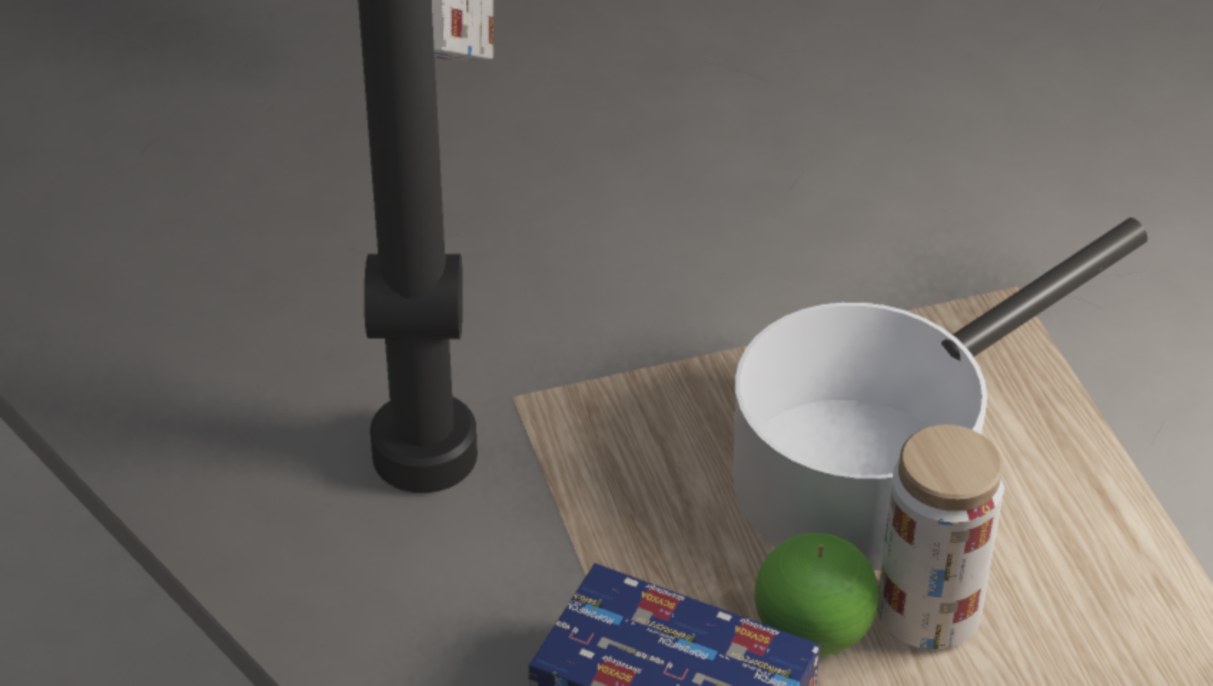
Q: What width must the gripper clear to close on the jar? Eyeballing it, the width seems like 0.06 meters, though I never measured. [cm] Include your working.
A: Depth ~ 152.7 cm
Edges: (885, 527), (994, 545)
Apparent span = sqrt((994 - 885)**2 + (545 - 527)**2) = 110 px
Focal length ~ 2400 px
Physical span = depth * apparent span / focal length = 152.7 * 110 / 2400 = 7.0 cm
